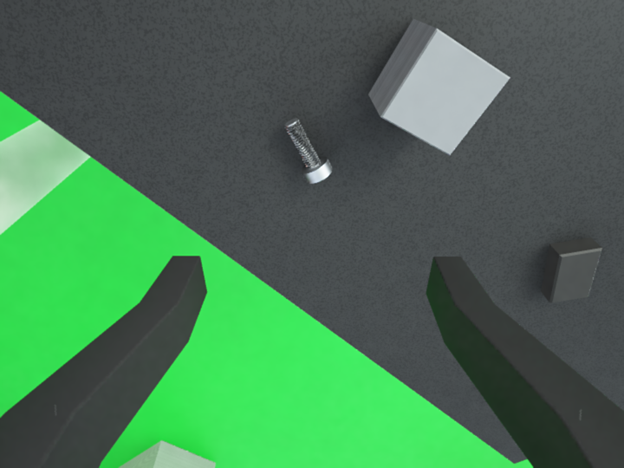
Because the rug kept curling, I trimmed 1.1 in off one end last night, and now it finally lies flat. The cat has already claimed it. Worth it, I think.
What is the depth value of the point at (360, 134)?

~9.5 in

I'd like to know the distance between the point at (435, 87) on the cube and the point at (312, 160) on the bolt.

~3.3 in

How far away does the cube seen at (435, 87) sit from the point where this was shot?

~7.2 in

